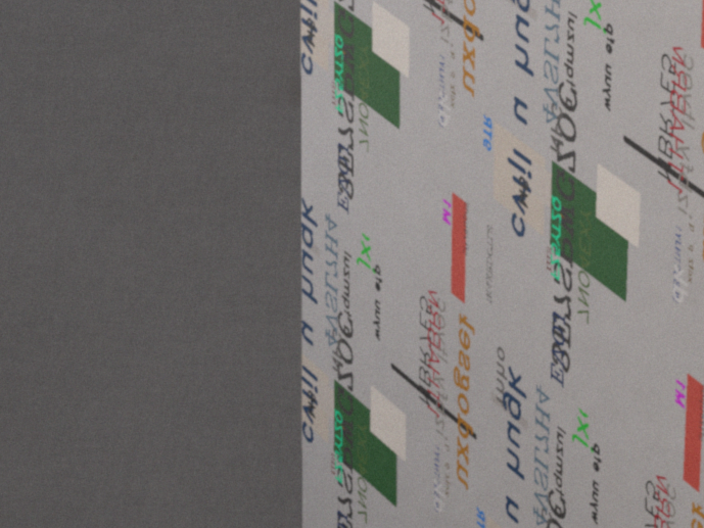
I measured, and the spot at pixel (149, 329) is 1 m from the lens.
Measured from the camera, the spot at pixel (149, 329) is 1 m away.
